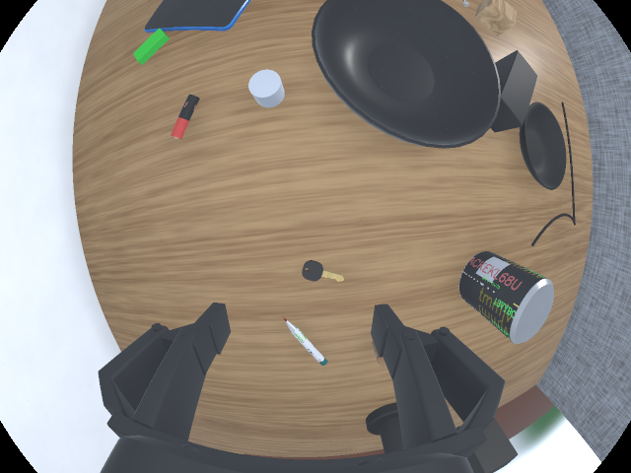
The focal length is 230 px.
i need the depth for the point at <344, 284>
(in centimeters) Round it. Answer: 24 cm
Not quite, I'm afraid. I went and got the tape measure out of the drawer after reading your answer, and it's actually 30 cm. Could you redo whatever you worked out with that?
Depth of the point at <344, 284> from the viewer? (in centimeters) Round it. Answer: 30 cm
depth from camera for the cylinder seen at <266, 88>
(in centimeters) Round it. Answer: 21 cm
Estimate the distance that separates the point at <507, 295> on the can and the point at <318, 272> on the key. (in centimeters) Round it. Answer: 24 cm
